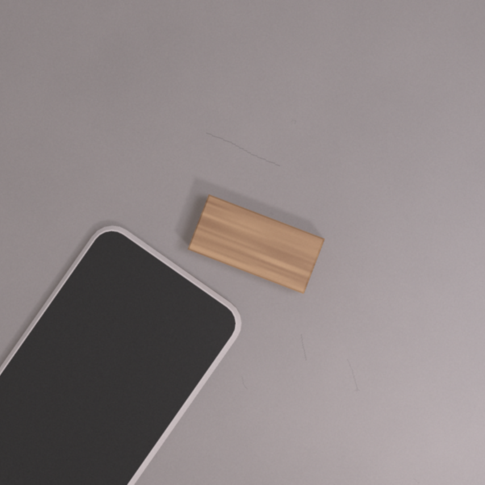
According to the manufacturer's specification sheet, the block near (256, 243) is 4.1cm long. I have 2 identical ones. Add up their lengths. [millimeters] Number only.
82
